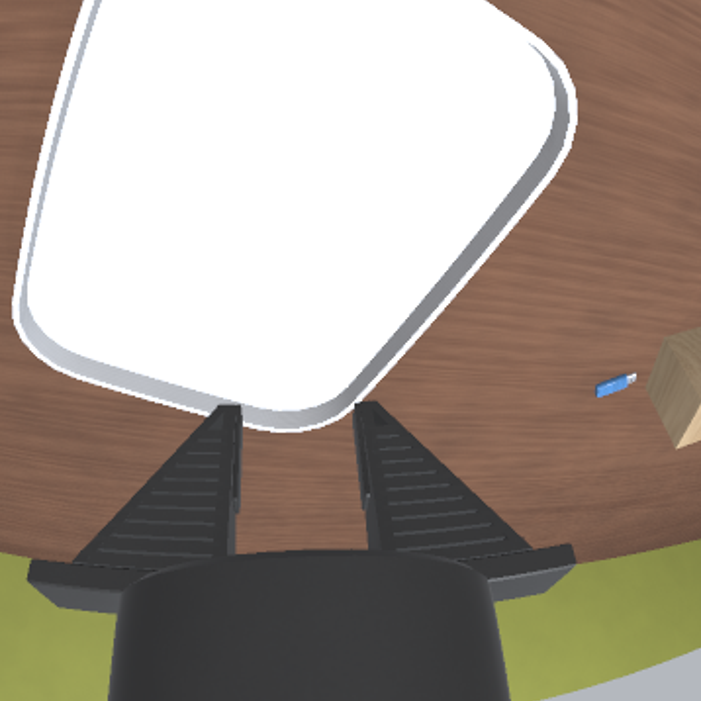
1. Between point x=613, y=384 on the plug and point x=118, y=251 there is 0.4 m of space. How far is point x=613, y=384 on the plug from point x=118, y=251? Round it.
Taking depth into account, point x=613, y=384 on the plug and point x=118, y=251 are 0.4 m apart.
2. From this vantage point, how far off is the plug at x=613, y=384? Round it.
The camera is separated from the plug at x=613, y=384 by 0.44 m.
